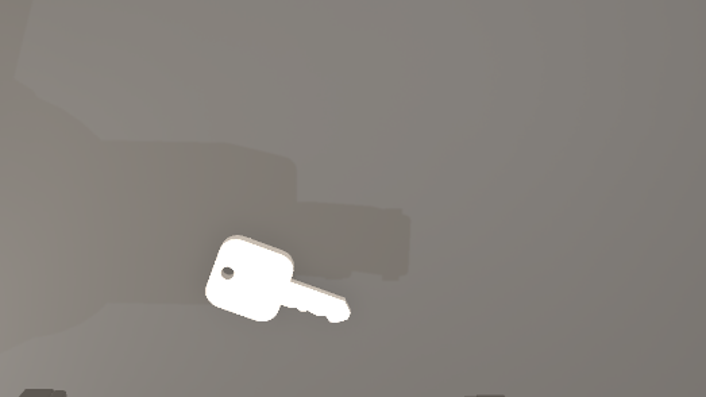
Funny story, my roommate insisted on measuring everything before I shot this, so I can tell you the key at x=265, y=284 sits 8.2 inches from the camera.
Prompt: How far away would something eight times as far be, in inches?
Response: 65.6 inches.

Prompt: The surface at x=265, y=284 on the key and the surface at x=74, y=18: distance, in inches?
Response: Approximately 3.6 inches.

